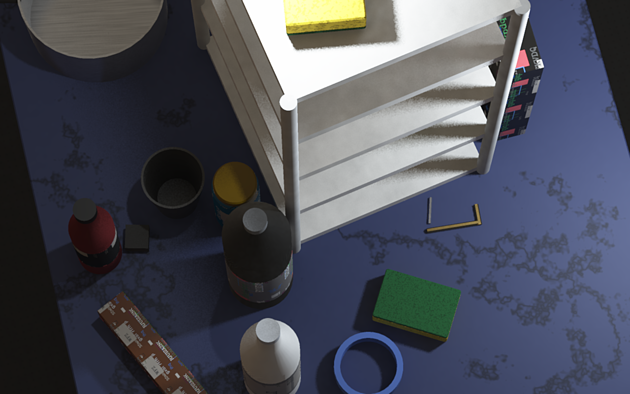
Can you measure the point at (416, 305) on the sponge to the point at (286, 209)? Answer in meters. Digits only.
0.27
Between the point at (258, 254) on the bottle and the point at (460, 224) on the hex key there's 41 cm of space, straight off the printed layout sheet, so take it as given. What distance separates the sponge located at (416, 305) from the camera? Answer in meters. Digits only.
3.52
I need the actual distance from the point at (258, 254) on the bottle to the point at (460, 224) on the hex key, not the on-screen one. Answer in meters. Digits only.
0.41
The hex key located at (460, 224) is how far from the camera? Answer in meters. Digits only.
3.58
